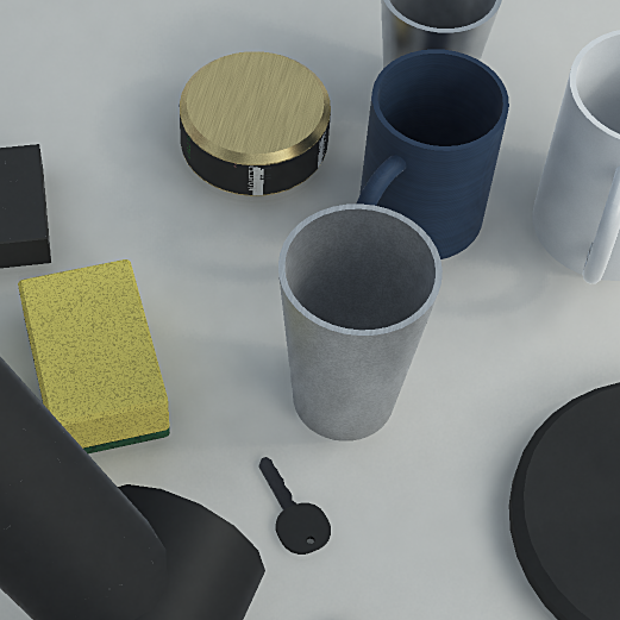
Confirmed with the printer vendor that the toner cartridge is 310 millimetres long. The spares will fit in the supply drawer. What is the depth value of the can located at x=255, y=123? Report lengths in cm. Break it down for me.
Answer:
Actual size ≈ 8.2 cm
Edges: (180, 123), (329, 123)
Size in pixels = 329 − 180 = 149 px
Focal length ≈ 1510 px
Depth = focal length × actual size / size in pixels = 1510 × 8.2 / 149 = 83.1 cm
